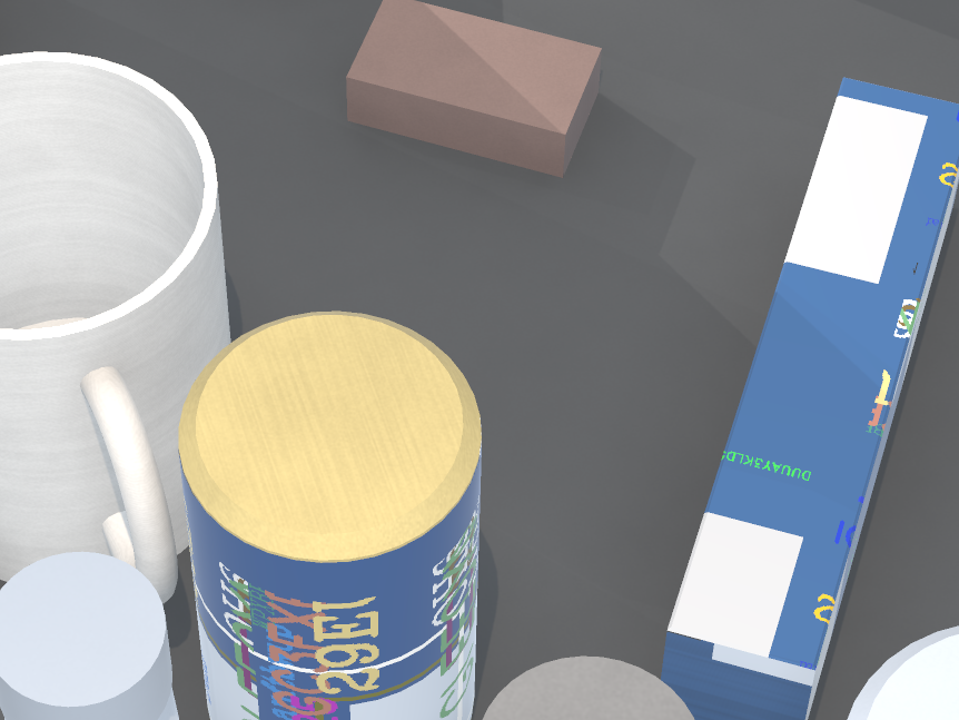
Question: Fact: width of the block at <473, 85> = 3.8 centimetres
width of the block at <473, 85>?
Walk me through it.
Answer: Physical size ≈ 3.8 cm, as given
So the width is 3.8 cm.
